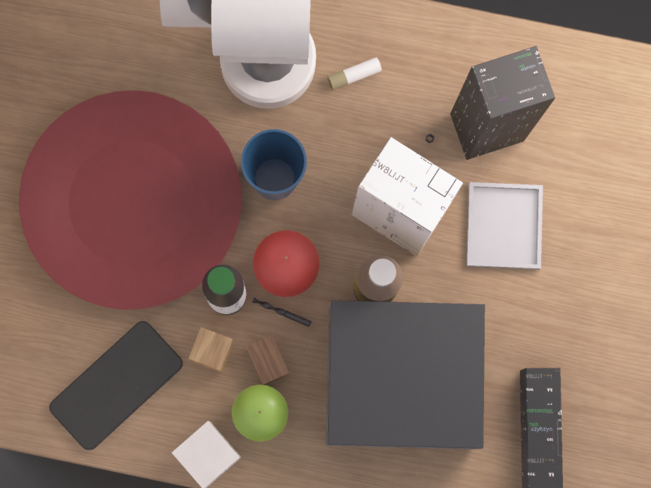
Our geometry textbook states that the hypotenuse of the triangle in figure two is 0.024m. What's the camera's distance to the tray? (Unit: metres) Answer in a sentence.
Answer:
Seen from the camera, the tray lies at a depth of 1.63m.
